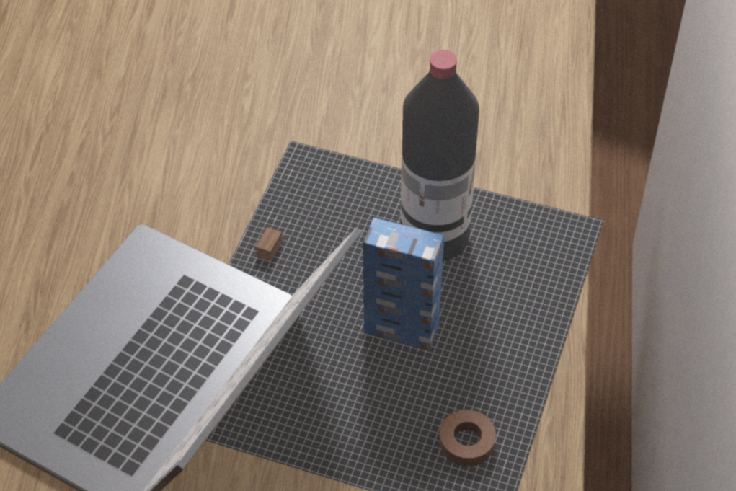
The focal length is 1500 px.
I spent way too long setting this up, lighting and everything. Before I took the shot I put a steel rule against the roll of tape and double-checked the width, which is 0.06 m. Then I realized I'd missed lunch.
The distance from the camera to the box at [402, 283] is 1.65 m.
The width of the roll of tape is 0.06 m.
